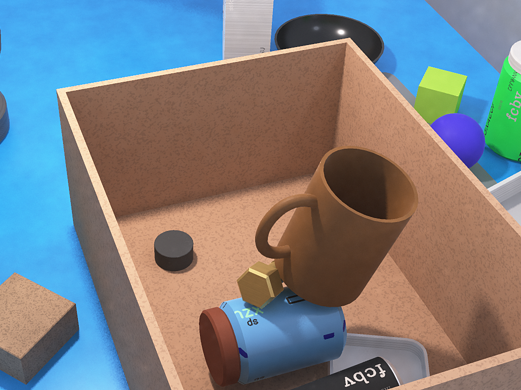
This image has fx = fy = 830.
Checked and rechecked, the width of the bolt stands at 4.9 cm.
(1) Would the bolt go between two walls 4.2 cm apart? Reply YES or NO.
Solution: NO
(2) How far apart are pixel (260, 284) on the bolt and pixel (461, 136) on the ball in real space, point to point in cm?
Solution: Around 47.1 cm
